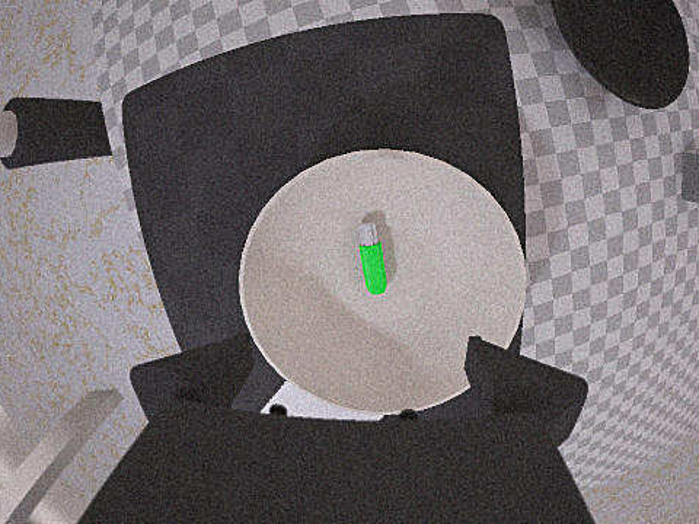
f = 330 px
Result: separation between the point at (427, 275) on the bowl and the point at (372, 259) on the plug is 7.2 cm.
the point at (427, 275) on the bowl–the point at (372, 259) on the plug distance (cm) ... 7.2
